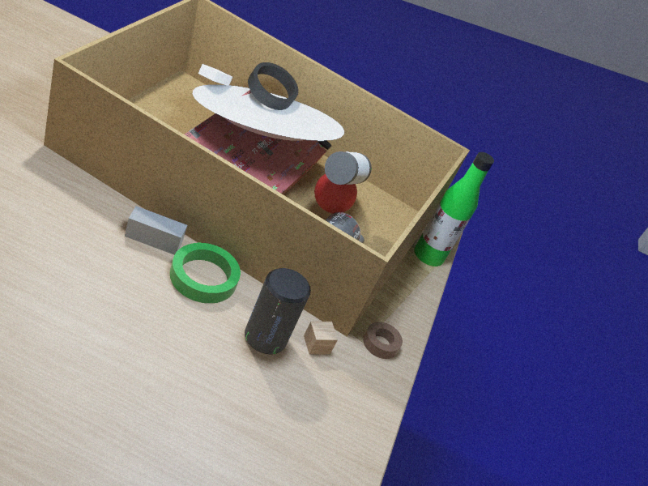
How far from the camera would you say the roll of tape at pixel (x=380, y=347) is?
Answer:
122.1 centimeters.
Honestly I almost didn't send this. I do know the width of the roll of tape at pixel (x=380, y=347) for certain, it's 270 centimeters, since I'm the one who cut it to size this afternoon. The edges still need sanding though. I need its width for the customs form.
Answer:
That 270 centimeters doesn't fit this picture. I'd estimate 5.8 centimeters.
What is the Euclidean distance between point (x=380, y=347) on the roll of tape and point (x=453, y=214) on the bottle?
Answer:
28.4 centimeters.
